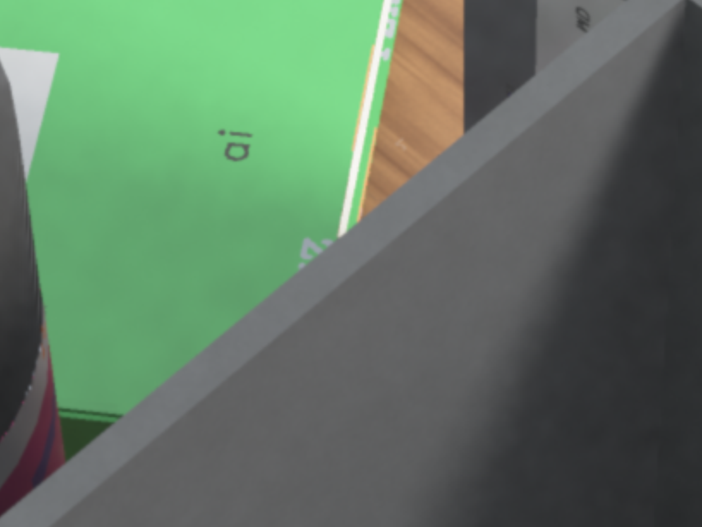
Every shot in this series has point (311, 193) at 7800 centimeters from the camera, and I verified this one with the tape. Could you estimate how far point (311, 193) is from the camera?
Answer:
Roughly 70.5 centimeters. The 7800 centimeters figure must have the wrong number or unit.
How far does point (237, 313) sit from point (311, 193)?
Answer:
2.8 centimeters
